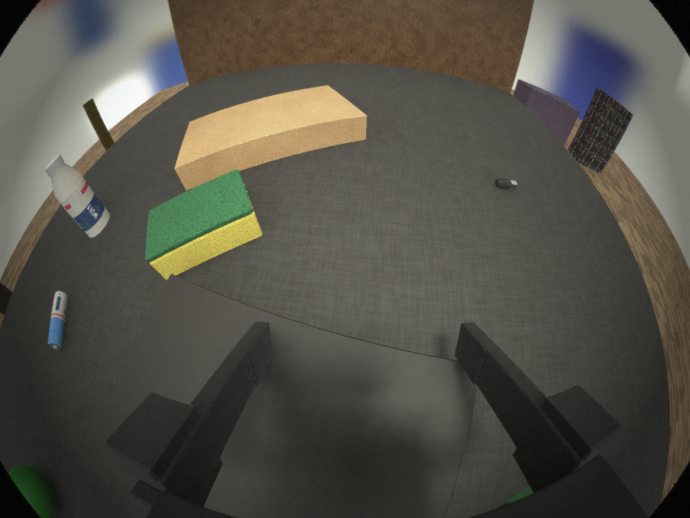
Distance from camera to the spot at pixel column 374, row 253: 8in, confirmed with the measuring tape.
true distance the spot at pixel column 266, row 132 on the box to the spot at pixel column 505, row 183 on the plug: 11.4in.
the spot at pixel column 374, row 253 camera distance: 8in.
